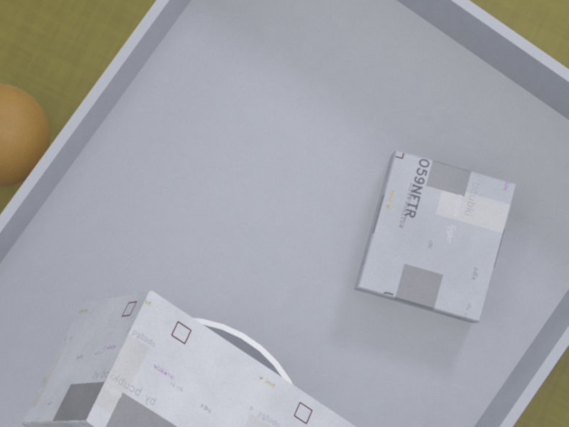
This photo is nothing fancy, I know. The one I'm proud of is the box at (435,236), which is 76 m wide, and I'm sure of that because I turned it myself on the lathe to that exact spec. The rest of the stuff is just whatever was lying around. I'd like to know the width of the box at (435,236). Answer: I think there's been a mix-up: it looks like 76 mm, not 76 m.
